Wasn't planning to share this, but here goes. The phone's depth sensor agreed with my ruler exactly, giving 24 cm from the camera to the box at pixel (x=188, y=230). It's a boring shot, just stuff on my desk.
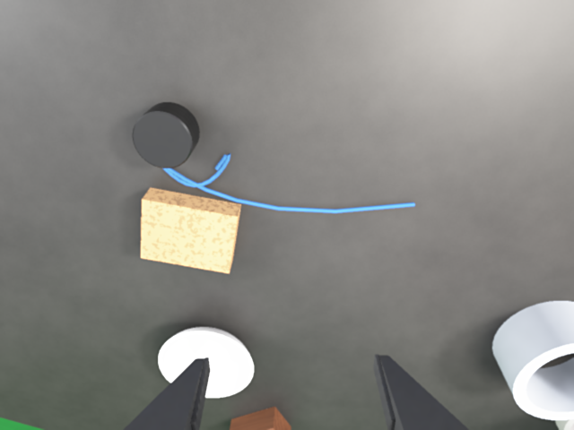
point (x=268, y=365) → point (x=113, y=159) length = 18 cm.
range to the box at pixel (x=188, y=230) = 24 cm.
